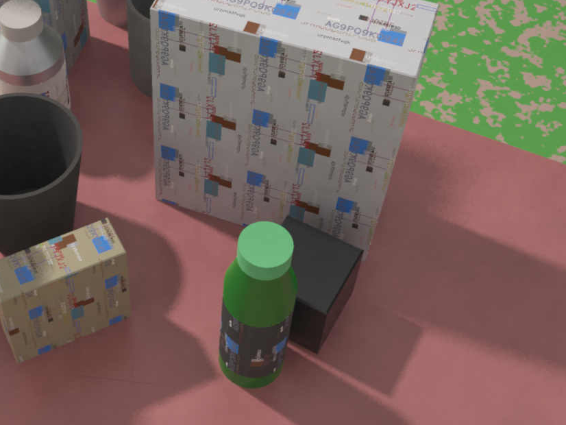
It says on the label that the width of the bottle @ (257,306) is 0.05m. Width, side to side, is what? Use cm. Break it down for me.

Actual size = 5.0 cm (as stated)
No estimate is needed, so the answer is 5.0 cm.
